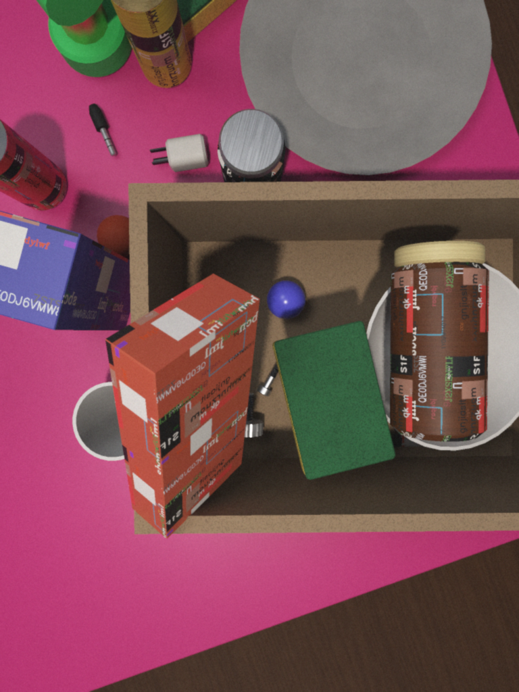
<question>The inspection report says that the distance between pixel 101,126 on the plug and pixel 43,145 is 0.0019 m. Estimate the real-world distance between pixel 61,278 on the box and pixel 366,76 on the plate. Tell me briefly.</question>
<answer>My estimate is 0.388 m.</answer>
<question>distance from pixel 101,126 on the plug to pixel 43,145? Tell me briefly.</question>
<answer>It looks closer to 0.069 m, so I'd double-check that 0.0019 m.</answer>
